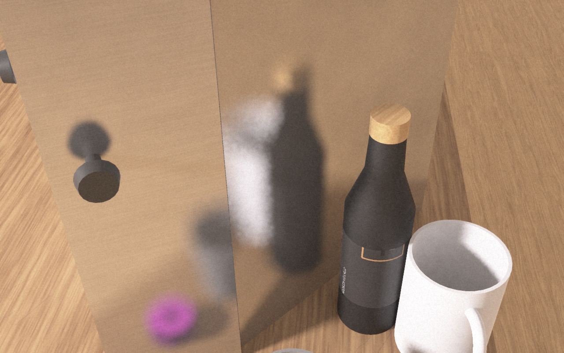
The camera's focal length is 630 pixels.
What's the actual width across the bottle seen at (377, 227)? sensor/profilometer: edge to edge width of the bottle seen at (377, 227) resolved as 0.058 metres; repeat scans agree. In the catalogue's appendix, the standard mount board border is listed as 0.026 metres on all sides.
0.058 metres
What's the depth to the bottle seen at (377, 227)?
~0.509 metres
